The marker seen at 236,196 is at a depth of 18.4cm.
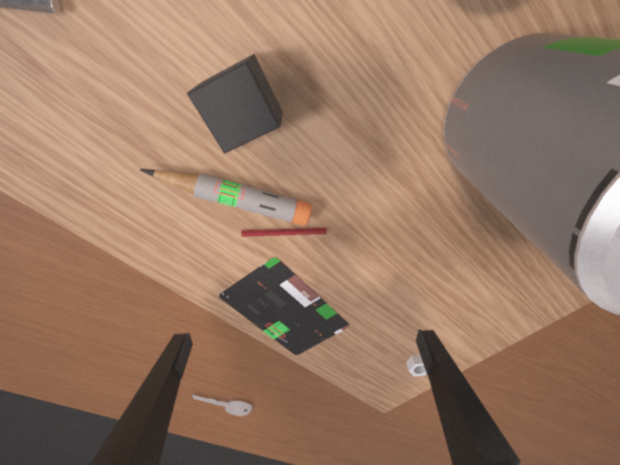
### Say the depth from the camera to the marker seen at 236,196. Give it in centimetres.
18.4 centimetres

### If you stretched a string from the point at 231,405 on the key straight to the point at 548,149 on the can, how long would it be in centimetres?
~31.1 centimetres

